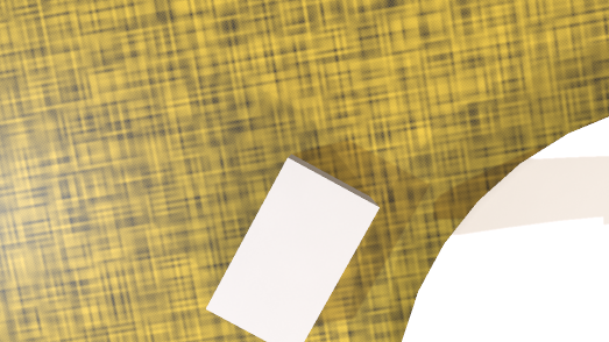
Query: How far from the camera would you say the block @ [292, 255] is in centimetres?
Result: Around 21.9 centimetres.
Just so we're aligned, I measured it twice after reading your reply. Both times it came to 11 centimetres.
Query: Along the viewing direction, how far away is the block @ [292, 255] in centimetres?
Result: 11 centimetres.
